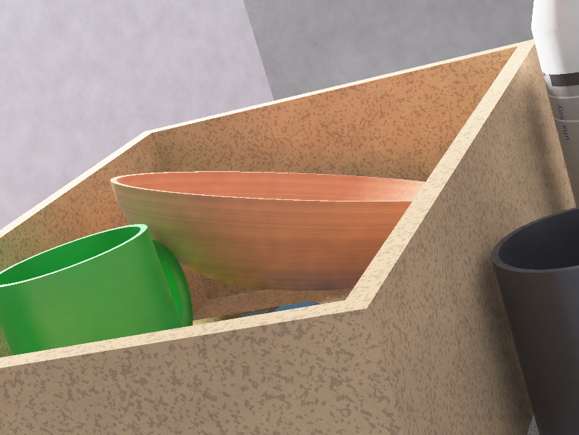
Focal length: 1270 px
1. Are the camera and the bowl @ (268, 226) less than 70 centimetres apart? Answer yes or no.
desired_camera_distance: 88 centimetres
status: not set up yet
yes
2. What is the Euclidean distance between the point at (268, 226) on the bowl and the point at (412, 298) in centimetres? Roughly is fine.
In the real scene, the point at (268, 226) on the bowl and the point at (412, 298) are separated by 16 centimetres, point to point.
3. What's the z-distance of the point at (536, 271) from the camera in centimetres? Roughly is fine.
The point at (536, 271) sits 48 centimetres from the camera.
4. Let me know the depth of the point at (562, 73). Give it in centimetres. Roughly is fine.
The camera sees the point at (562, 73) at a depth of 64 centimetres.
